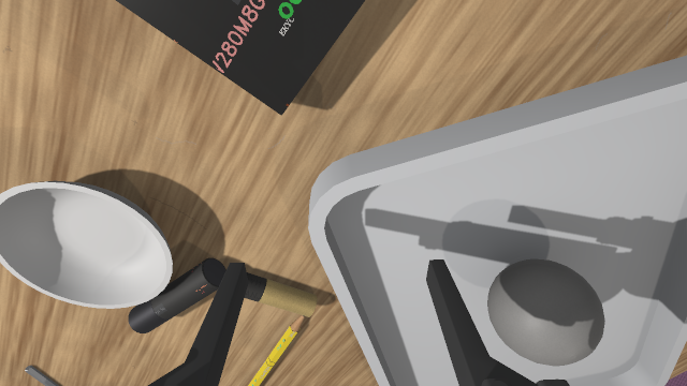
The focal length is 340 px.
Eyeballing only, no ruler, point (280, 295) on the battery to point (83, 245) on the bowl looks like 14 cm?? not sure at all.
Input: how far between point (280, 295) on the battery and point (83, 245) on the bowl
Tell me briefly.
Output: Estimated: 11 cm.
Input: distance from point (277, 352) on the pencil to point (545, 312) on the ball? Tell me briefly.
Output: Around 17.3 cm, point to point.
